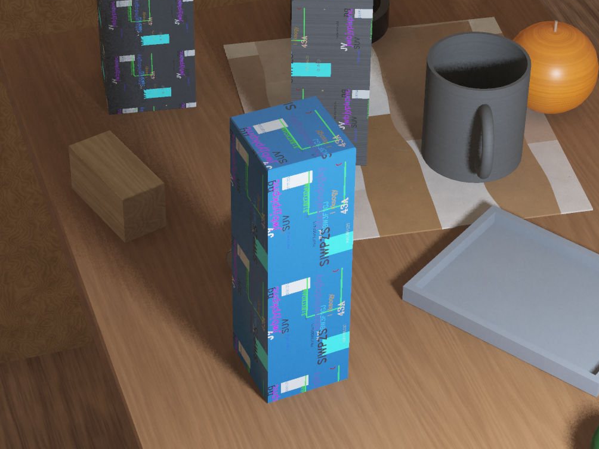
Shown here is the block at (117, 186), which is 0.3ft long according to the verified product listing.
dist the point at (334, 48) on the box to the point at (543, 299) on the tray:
0.8ft
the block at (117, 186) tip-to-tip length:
0.3ft
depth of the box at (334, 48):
4.7ft
